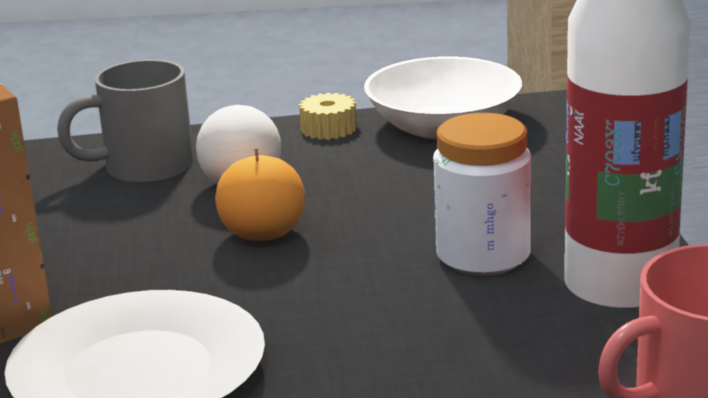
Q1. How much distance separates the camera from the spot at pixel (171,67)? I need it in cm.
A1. about 116.4 cm

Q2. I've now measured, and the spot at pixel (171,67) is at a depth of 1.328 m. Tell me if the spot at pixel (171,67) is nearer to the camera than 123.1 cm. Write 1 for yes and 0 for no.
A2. 0

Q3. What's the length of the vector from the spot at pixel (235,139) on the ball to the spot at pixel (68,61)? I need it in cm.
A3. about 340.4 cm

